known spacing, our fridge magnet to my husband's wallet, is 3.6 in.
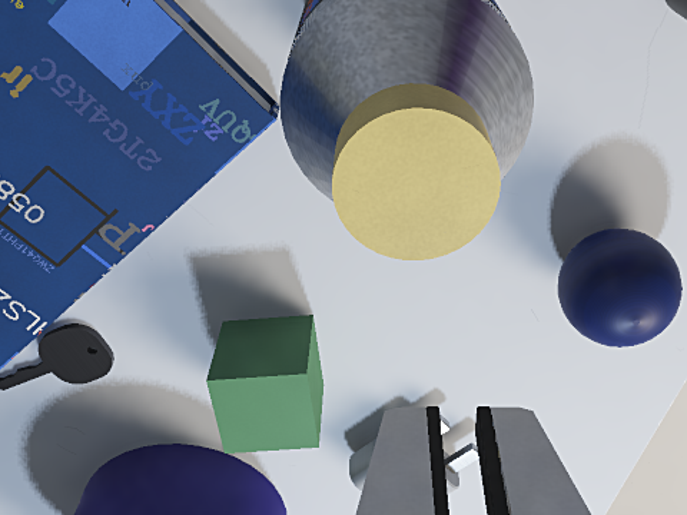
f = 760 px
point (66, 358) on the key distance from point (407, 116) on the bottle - 9.3 in
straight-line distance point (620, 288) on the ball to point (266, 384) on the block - 5.1 in
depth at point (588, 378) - 12.6 in
